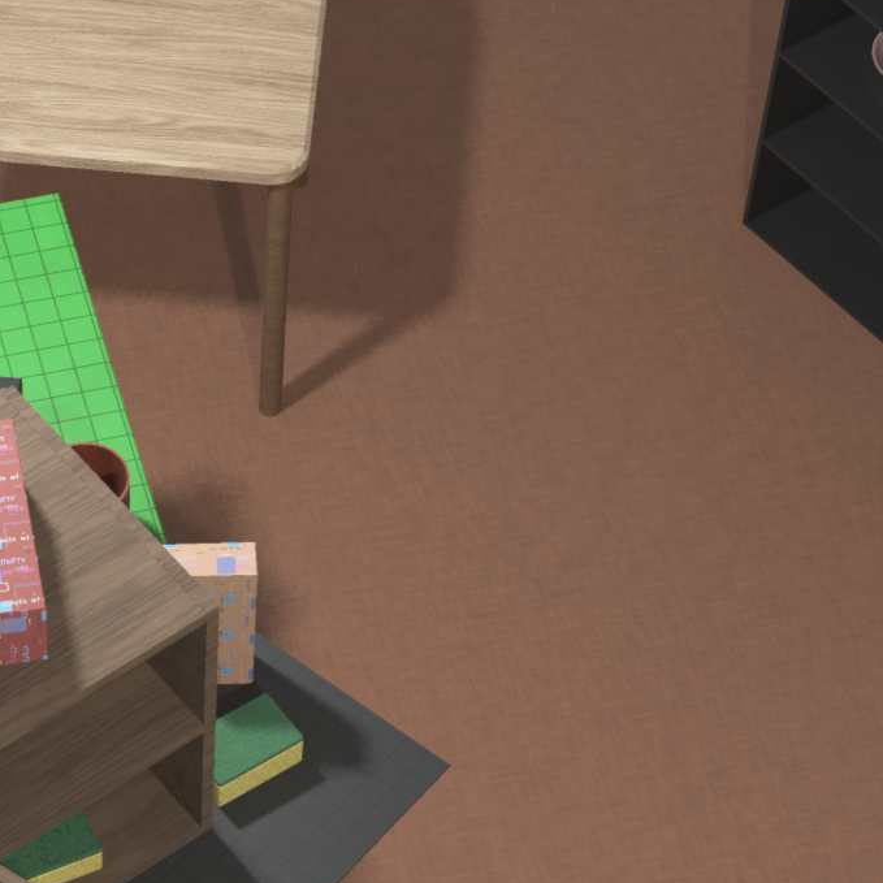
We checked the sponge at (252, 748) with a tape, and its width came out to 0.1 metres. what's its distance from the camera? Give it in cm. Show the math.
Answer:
Physical size ≈ 10.0 cm (from the question)
Edge pixels: (214, 765), (290, 722)
Size in the image = √((290 − 214)² + (765 − 722)²) = 87 px
Focal length ≈ 3910 px
Depth = focal length × physical size / size in the image = 3910 × 10.0 / 87 = 449.4 cm
